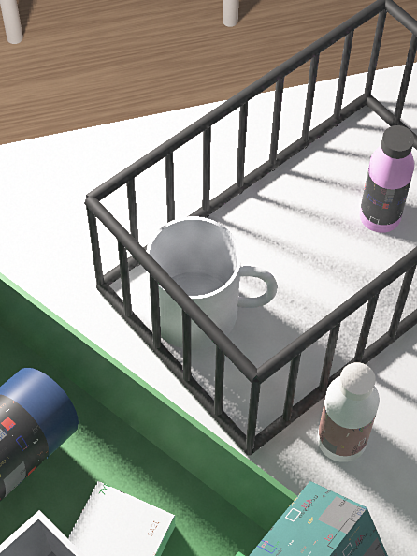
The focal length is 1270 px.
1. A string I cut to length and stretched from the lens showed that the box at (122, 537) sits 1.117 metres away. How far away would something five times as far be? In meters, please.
5.585 metres
